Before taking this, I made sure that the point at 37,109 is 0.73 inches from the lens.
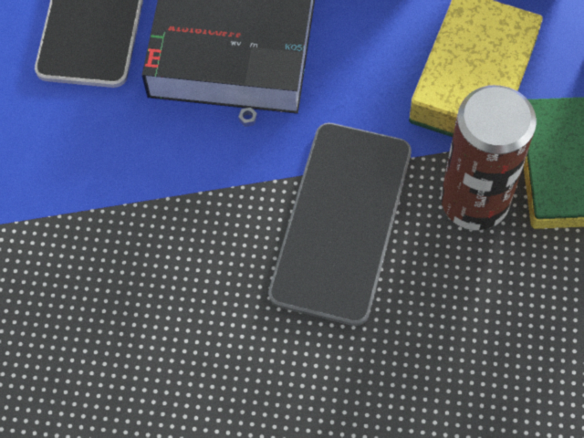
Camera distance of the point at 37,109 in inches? Roughly 39.2 inches. The 0.73 inches figure must have the wrong number or unit.
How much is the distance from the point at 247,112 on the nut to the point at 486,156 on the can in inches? approx. 9.1 inches
